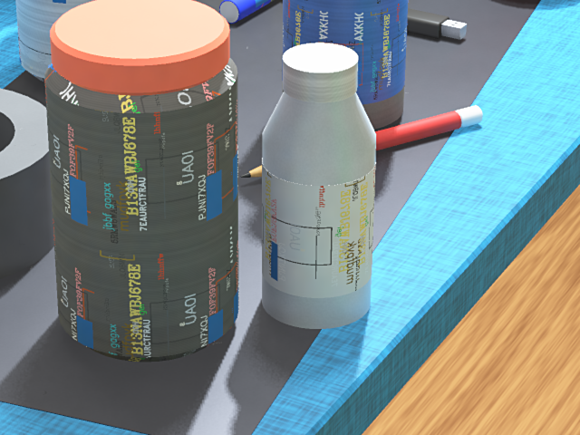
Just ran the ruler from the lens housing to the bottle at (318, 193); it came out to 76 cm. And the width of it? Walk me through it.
Depth = 76.0 cm (as stated)
Endpoints: (262, 186), (374, 186)
Span in pixels = 374 - 262 = 112 px
Focal length ≈ 1870 px
Actual span = depth · span in pixels / focal length = 76.0 · 112 / 1870 = 4.6 cm
